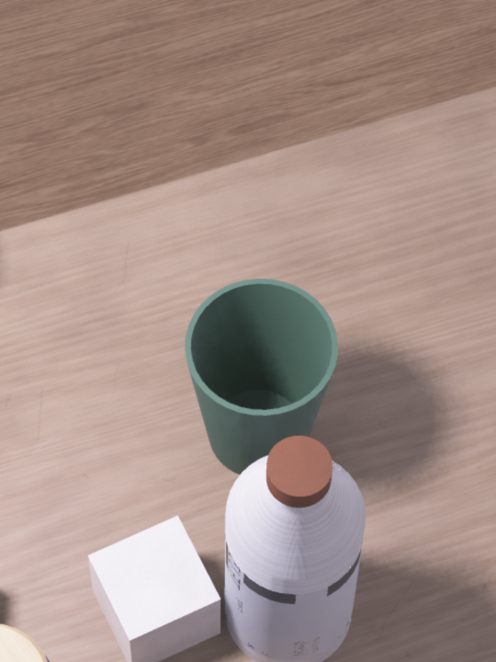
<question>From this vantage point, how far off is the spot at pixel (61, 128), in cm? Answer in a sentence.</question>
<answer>It's roughly 232.1cm from the lens.</answer>
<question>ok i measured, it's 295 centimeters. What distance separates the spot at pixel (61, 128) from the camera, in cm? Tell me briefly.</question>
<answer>Depth: 295cm.</answer>
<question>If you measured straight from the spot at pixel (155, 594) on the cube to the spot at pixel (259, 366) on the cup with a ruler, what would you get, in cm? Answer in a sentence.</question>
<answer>It comes to 19.1cm.</answer>
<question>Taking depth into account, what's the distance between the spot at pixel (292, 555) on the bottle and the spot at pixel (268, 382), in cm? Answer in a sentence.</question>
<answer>It comes to 25.4cm.</answer>
